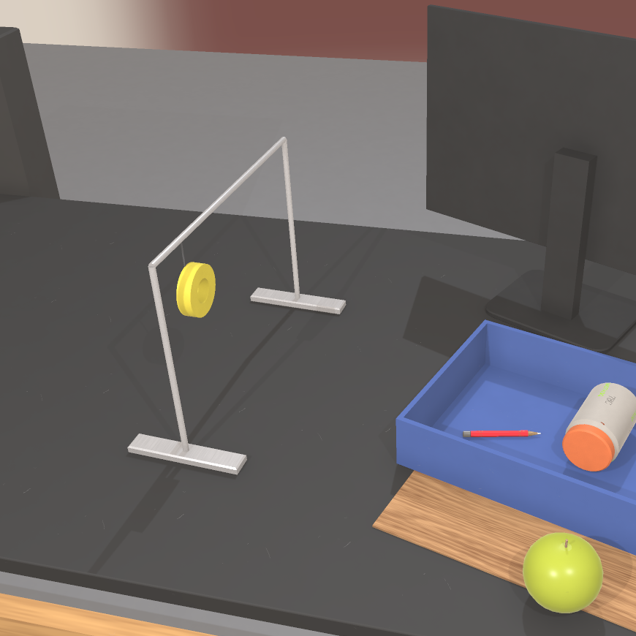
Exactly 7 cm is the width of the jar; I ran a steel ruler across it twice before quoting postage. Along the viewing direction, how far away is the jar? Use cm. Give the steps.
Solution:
Physical size = 7.0 cm, as given
Endpoints: (578, 412), (624, 442)
Size in pixels = √((624 - 578)² + (442 - 412)²) = 55 px
Focal length ≈ 900 px
Depth = focal length × physical size / size in pixels = 900 × 7.0 / 55 = 114.5 cm
